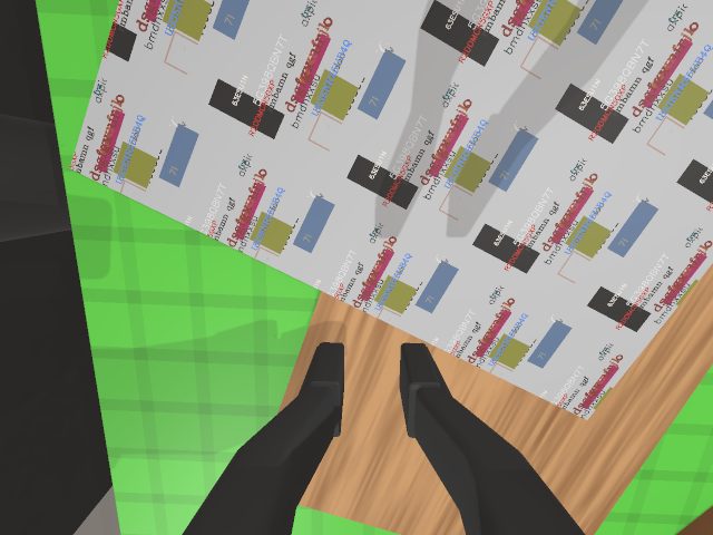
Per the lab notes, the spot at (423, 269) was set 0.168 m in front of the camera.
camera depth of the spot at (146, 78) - 0.147 m
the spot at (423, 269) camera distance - 0.168 m
